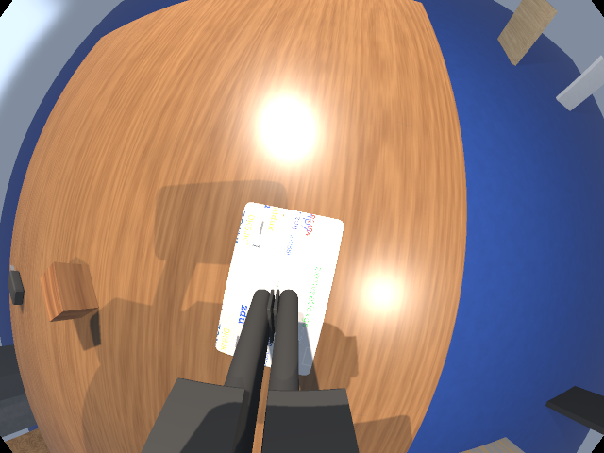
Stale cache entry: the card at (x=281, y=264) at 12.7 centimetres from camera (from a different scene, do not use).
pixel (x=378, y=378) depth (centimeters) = 10.2
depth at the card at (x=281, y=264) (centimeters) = 11.5
